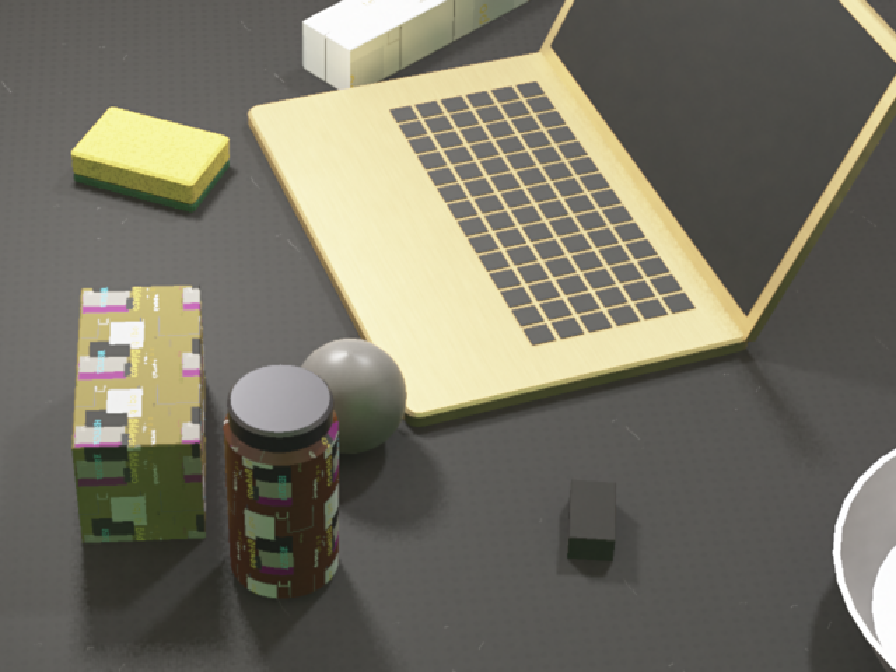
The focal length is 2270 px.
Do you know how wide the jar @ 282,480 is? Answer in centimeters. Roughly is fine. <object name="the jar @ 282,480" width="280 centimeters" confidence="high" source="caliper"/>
It looks closer to 6 centimeters, so I'd double-check that 280 centimeters.
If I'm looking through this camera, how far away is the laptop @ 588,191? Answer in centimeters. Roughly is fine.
About 152 centimeters
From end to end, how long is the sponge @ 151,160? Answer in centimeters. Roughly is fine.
About 10 centimeters
